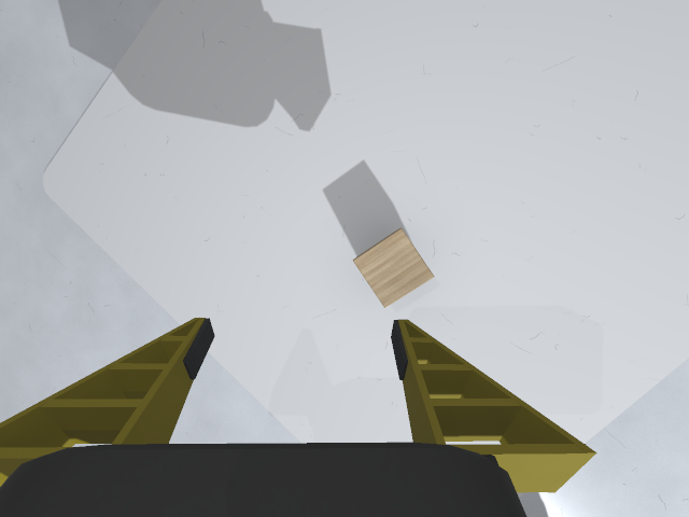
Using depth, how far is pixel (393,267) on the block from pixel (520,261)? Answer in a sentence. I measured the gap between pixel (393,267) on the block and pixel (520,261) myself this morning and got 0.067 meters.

The direct distance between pixel (393,267) on the block and pixel (520,261) works out to 0.067 meters.

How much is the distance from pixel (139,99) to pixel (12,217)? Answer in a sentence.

The direct distance between pixel (139,99) and pixel (12,217) works out to 0.11 meters.

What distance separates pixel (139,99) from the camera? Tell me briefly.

Pixel (139,99) has a depth from the camera of 0.16 meters.

